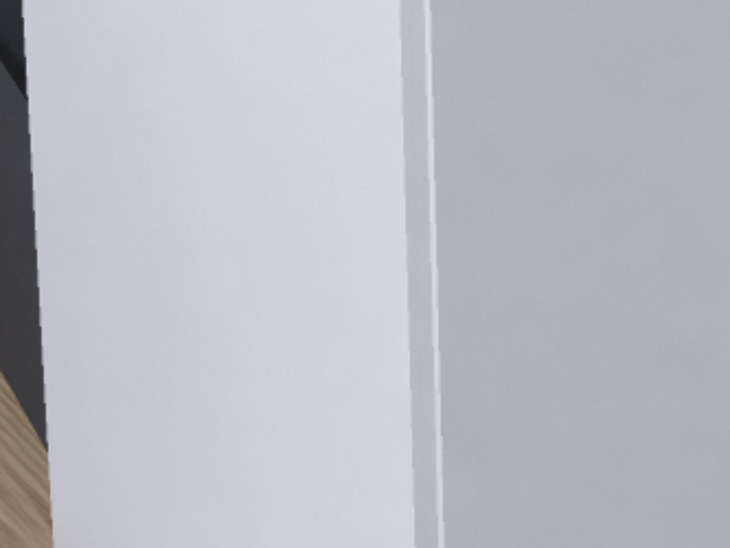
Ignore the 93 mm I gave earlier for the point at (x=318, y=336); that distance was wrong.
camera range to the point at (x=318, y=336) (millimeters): 1136
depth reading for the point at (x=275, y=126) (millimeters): 1146
